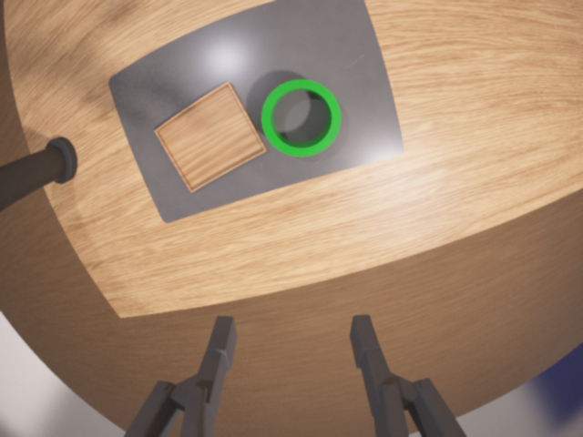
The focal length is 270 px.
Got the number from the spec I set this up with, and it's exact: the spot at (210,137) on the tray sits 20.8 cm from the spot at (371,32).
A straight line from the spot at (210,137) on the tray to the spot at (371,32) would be 20.8 cm long.
